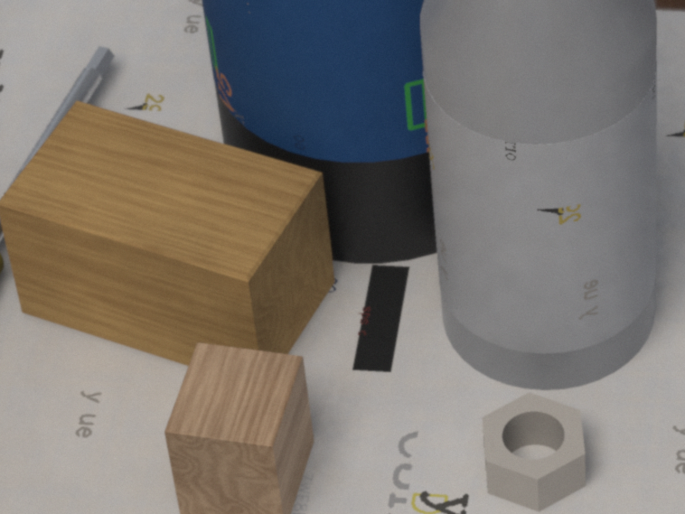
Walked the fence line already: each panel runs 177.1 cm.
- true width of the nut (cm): 2.6
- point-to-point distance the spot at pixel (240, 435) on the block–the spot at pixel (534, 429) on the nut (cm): 8.2
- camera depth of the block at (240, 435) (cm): 72.3
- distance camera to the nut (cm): 75.9
